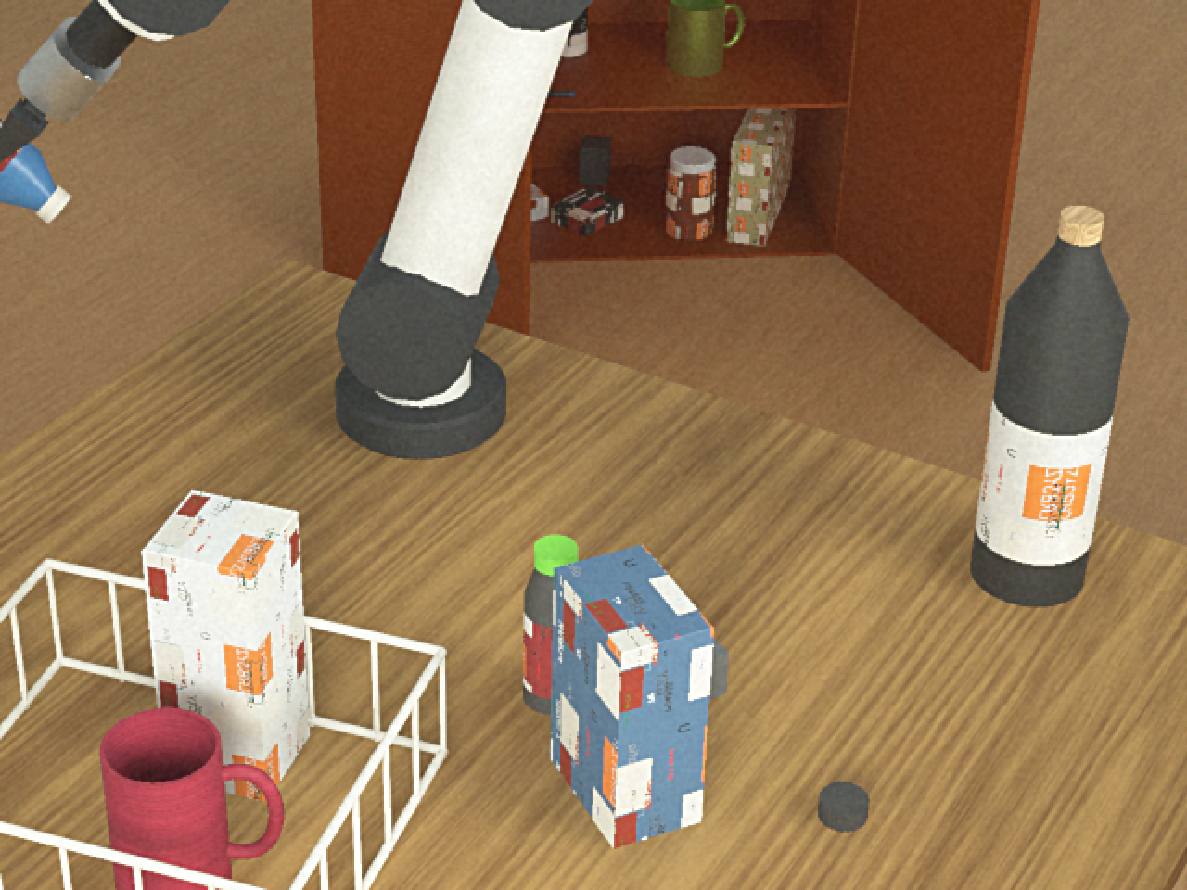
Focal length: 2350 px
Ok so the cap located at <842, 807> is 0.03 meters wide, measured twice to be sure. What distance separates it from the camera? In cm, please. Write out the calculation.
Physical size ~ 3.0 cm (as stated)
Endpoints: (818, 807), (867, 807)
Size in pixels = 867 - 818 = 49 px
Depth = focal length * physical size / size in pixels = 2350 * 3.0 / 49 = 143.9 cm
